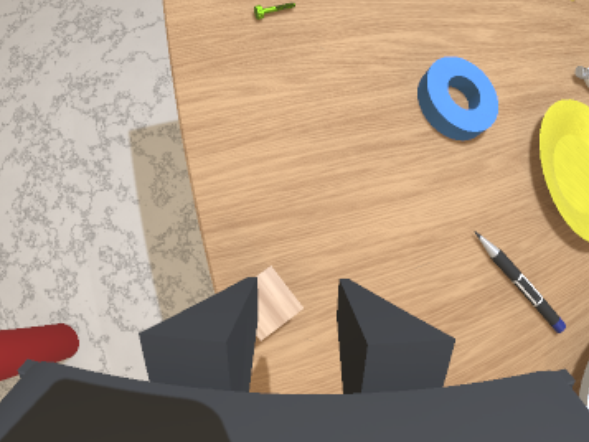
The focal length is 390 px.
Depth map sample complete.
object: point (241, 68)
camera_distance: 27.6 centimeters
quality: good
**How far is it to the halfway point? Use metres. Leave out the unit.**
0.138

